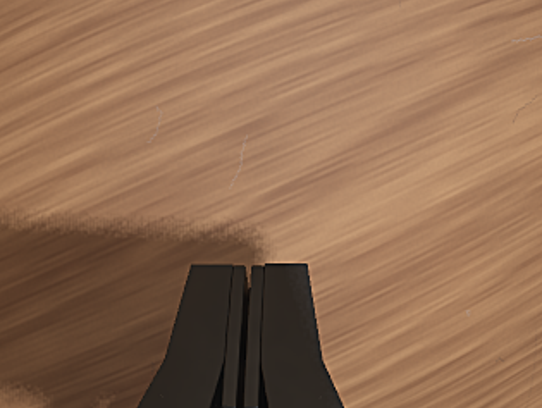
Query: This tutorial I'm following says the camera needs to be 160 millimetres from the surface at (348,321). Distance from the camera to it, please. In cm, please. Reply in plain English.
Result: I'd estimate 11.7 cm.
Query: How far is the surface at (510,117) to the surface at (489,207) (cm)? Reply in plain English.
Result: Close to 2.2 cm.
